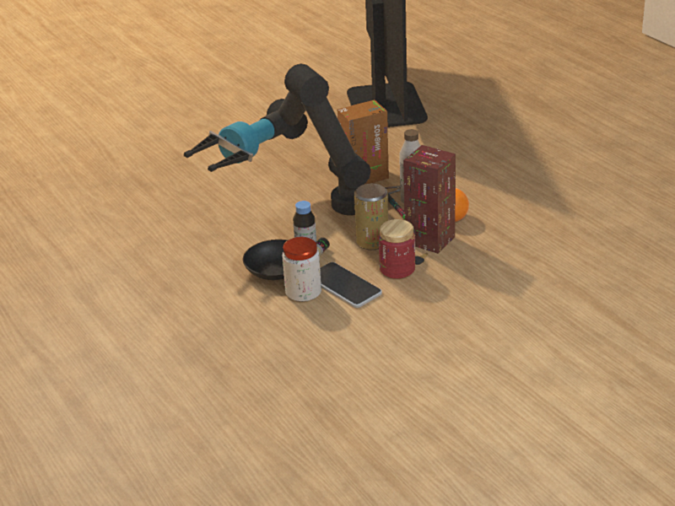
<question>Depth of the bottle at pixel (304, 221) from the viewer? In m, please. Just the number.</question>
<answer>2.46</answer>
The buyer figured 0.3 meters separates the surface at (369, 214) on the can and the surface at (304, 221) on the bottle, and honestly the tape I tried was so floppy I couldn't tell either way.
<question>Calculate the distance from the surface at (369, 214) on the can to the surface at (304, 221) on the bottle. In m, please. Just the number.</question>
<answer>0.13</answer>
